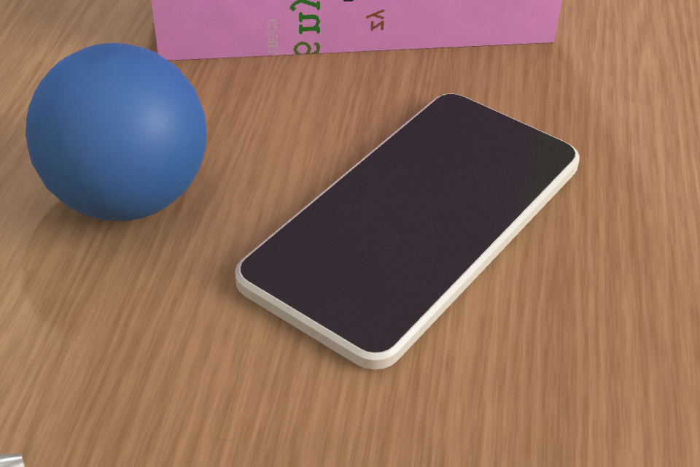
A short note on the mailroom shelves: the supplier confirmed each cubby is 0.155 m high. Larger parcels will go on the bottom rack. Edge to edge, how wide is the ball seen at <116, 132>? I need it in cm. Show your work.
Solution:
Distance ≈ 38.4 cm
Opposite edges: (25, 132), (205, 132)
Span in pixels = 205 − 25 = 180 px
Focal length ≈ 1050 px
Real span = distance × span in pixels ÷ focal length = 38.4 × 180 ÷ 1050 = 6.6 cm
